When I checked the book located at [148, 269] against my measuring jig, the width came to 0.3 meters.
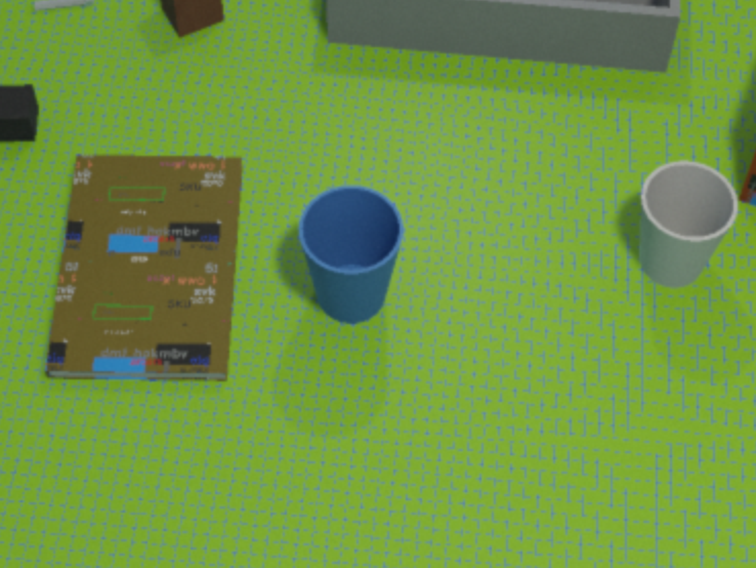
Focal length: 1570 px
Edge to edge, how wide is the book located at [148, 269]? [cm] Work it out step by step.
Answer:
Actual size: about 30.0 cm (your figure)
So the width is 30.0 cm.
